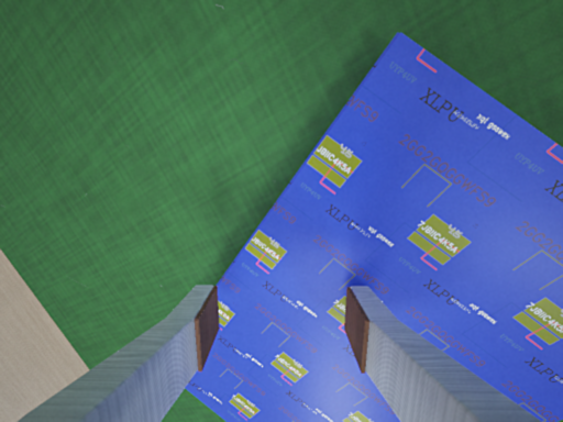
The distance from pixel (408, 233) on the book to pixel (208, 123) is 11 centimetres.
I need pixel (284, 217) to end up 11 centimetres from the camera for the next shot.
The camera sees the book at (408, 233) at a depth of 9 centimetres.
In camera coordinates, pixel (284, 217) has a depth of 10 centimetres.
